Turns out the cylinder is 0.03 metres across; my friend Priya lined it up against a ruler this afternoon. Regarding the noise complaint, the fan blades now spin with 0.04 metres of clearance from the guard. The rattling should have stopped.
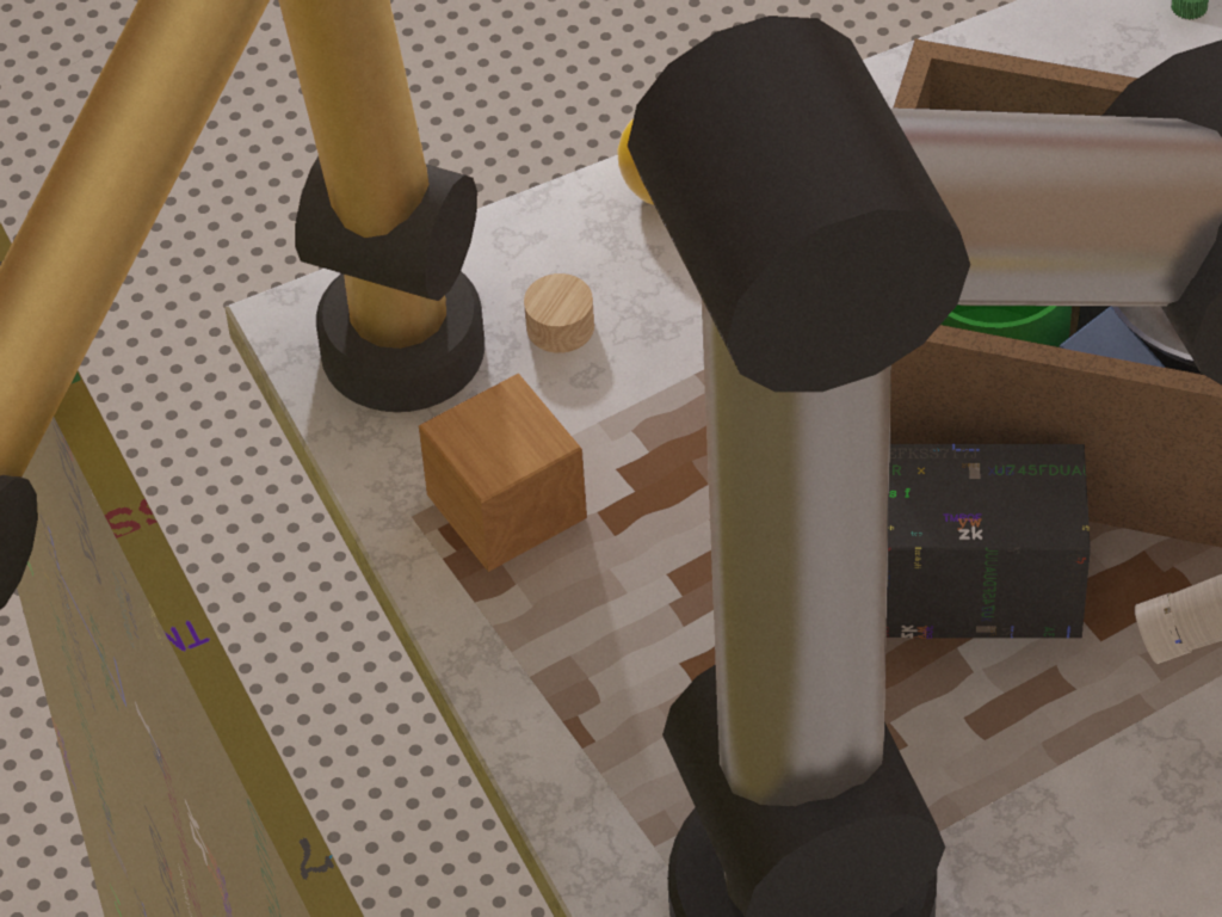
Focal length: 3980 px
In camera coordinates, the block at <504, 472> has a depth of 1.66 metres.
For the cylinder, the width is 0.03 metres.
